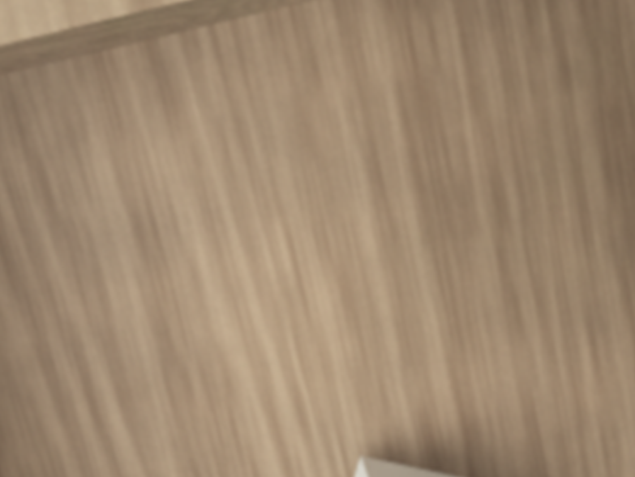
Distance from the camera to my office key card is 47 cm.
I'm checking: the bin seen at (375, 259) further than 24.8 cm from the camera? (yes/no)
No.
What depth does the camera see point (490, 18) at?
Approximately 16.4 cm.
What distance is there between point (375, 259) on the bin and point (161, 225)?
Approximately 5 cm.
